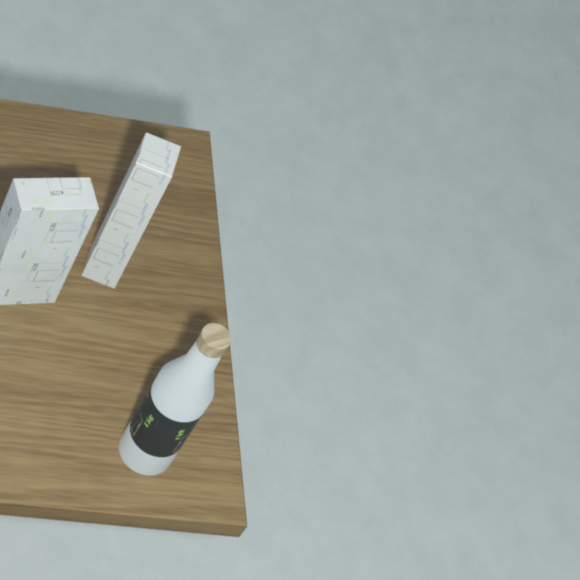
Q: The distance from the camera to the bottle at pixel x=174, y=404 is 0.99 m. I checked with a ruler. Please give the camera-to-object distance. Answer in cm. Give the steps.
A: Depth ≈ 99.0 cm (given)
No estimate is needed, so the answer is 99.0 cm.
